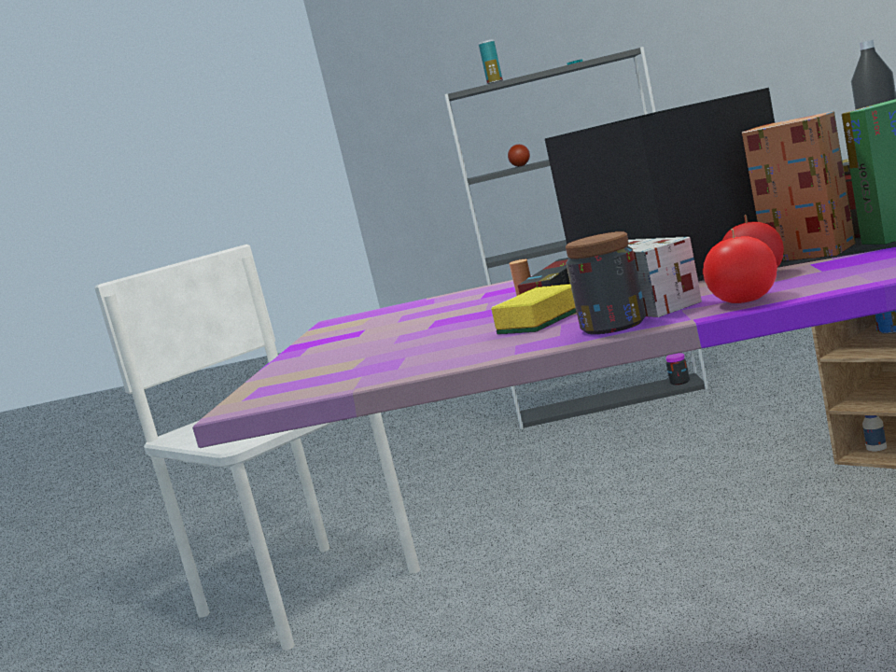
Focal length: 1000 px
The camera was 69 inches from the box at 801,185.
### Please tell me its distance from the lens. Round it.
69 inches.

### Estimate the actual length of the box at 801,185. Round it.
Around 10 inches.

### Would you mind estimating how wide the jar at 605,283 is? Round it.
Around 4 inches.

